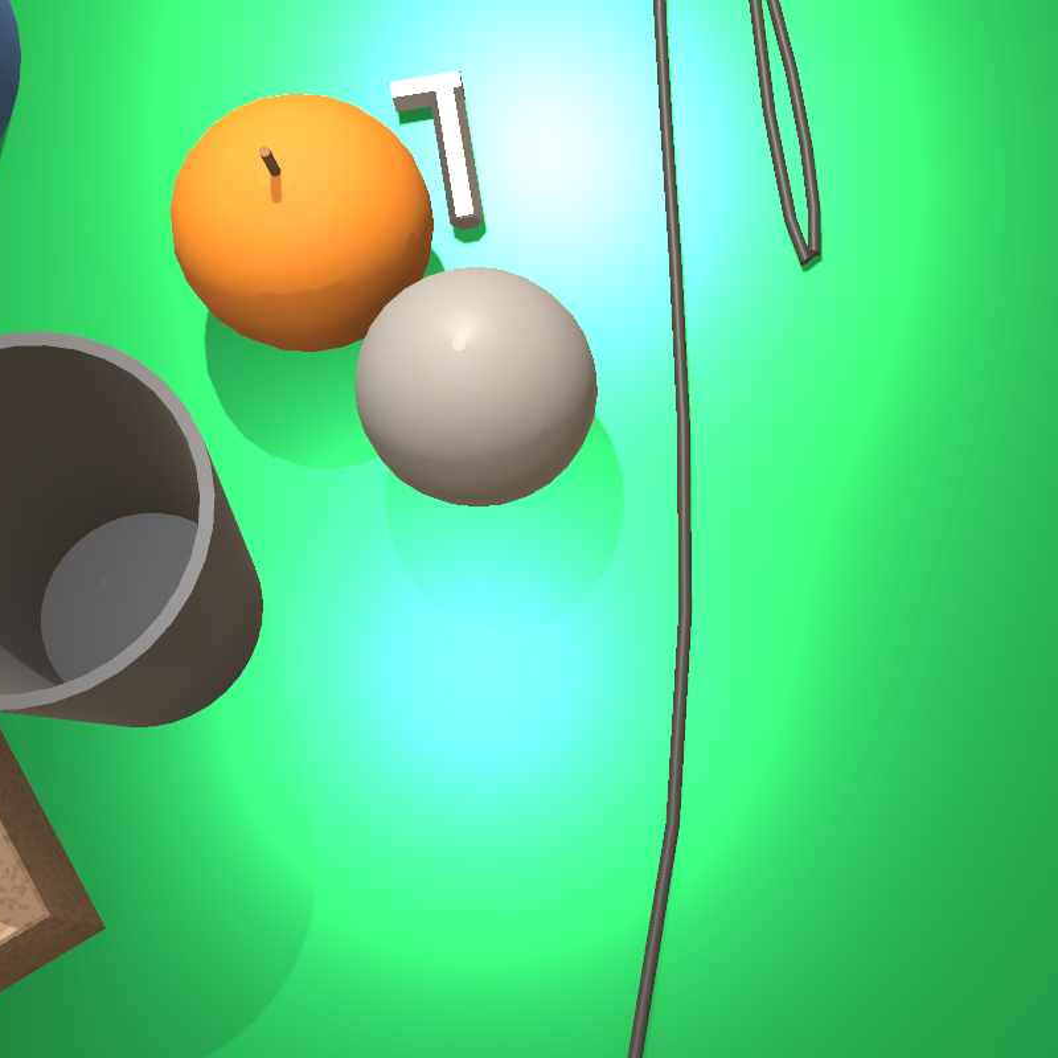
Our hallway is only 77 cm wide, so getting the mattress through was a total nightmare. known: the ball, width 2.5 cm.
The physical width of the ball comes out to 2.5 cm.
